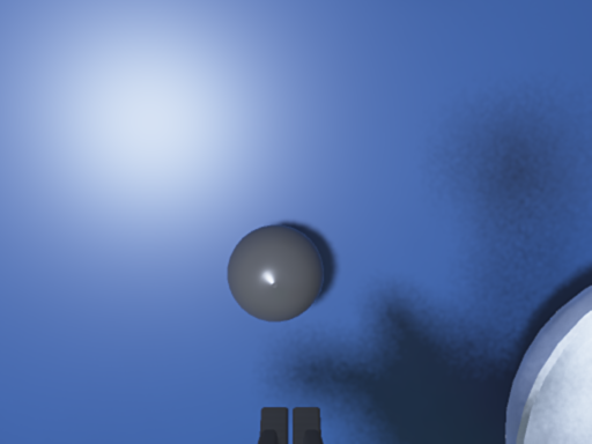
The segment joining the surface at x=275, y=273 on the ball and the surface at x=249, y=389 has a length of 8.2 centimeters.
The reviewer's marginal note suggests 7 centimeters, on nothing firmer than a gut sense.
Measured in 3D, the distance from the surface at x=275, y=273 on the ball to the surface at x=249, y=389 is 8.2 centimeters.
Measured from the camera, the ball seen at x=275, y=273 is 23.6 centimeters away.
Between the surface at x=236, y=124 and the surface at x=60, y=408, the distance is 16.5 centimeters.
